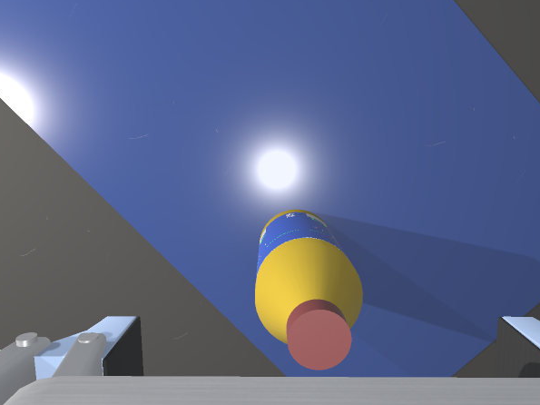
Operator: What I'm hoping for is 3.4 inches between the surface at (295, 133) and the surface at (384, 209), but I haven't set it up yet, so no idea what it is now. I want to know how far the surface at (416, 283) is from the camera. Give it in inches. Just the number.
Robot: 15.1
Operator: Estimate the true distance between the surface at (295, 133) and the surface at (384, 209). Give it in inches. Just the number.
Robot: 4
